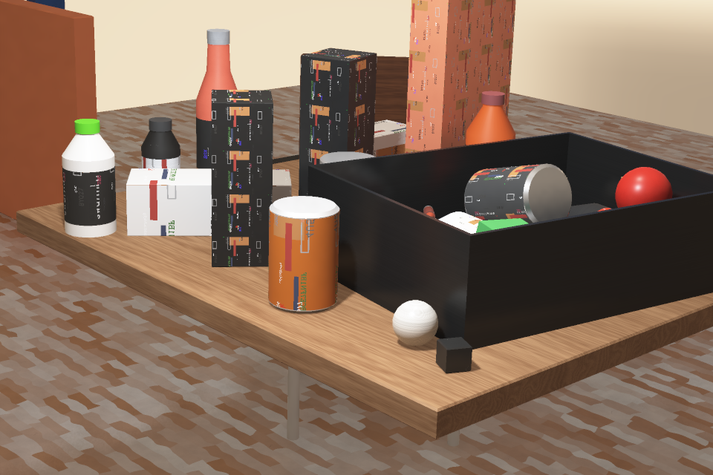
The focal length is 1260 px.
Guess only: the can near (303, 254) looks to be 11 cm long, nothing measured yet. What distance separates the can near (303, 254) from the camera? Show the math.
Physical size ≈ 12.5 cm
Edges: (303, 313), (304, 196)
Apparent size = √((304 − 303)² + (313 − 196)²) = 117 px
Distance from the camera = focal length × physical size ÷ apparent size = 1260 × 12.5 ÷ 117 = 134.6 cm
